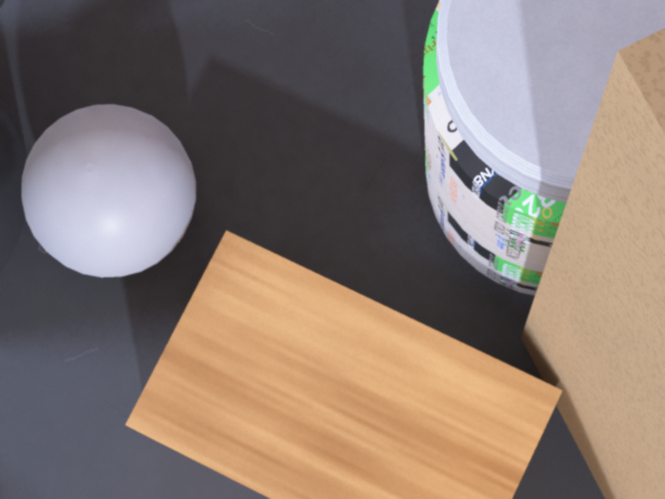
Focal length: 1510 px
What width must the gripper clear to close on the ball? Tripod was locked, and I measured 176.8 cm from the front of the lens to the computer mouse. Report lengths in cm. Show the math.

Distance from the camera ~ 38.5 cm
Edge pixels: (30, 229), (184, 152)
Span in the image = sqrt((184 - 30)**2 + (229 - 152)**2) = 172 px
Real span = distance from the camera * span in the image / focal length = 38.5 * 172 / 1510 = 4.4 cm
